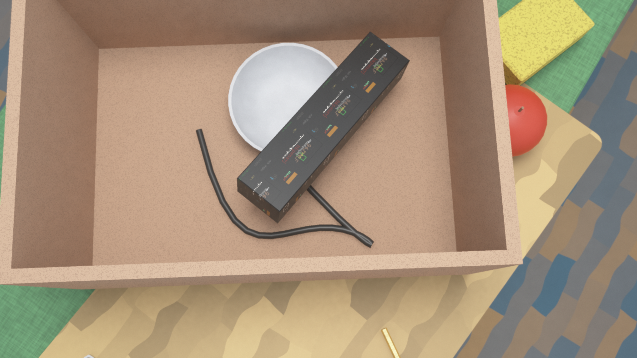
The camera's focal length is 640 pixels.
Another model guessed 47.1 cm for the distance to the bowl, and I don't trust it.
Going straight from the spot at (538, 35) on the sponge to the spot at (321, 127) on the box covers 24.7 cm.
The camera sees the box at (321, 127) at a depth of 56.7 cm.
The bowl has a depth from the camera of 65.5 cm.
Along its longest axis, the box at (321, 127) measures 19.7 cm.
